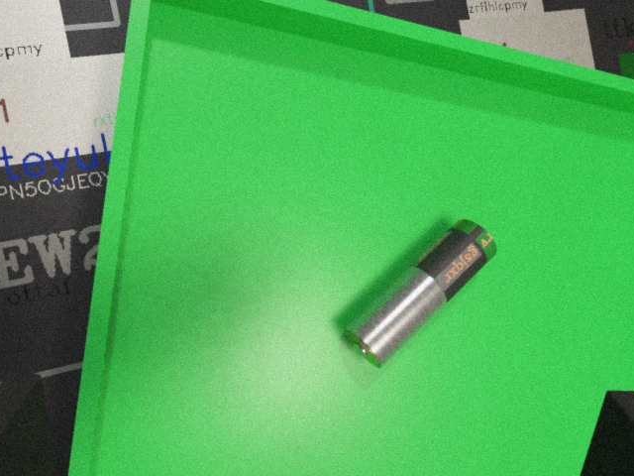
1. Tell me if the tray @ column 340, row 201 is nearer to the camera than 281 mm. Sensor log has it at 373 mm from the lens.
no
